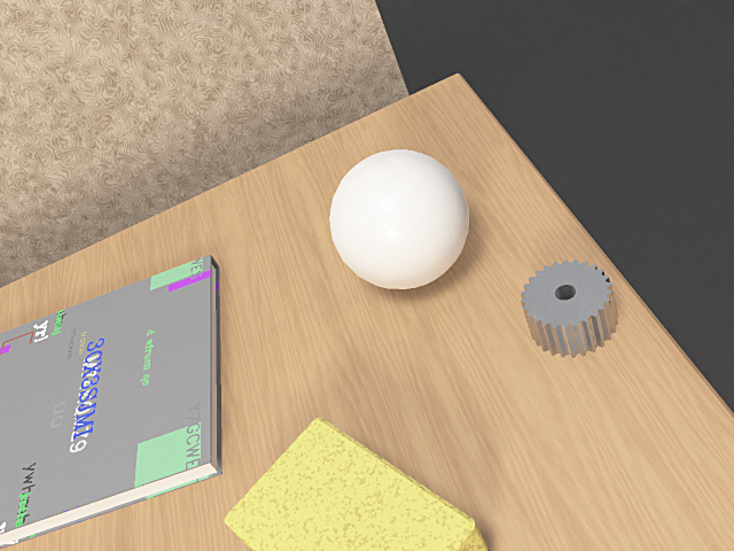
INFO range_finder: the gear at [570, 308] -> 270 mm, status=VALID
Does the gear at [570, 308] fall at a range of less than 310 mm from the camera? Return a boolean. true
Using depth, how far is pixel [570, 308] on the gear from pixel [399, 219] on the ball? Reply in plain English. I get 66 mm.
